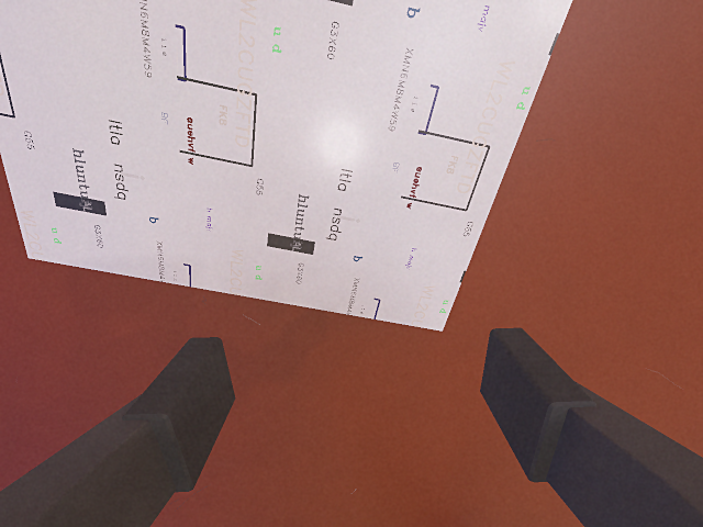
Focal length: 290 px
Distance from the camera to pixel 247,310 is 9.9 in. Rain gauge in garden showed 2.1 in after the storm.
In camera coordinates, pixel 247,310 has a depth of 9.9 in.
